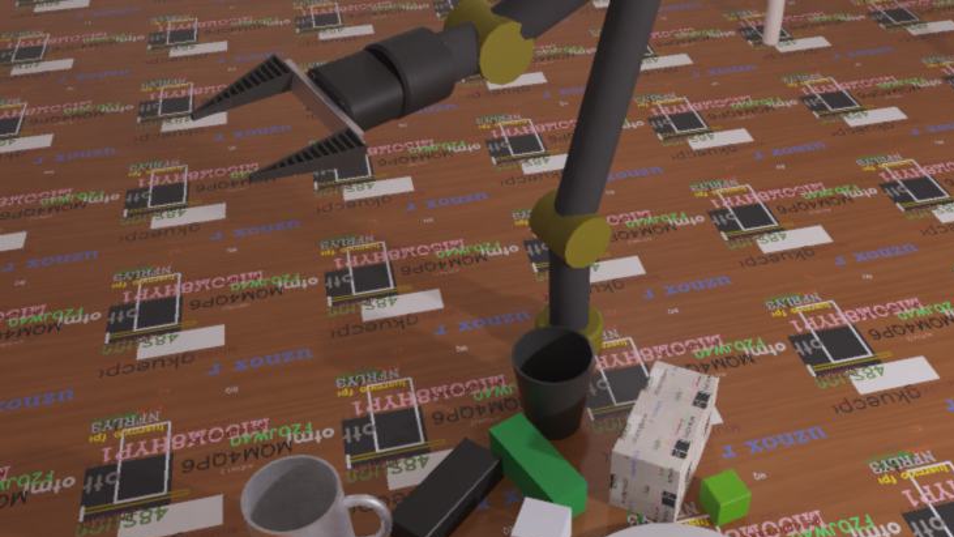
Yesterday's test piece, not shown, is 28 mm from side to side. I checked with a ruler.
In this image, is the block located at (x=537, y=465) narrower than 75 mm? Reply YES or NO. YES.
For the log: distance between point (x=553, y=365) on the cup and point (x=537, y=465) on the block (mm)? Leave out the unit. 130
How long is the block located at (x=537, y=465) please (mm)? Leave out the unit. 117
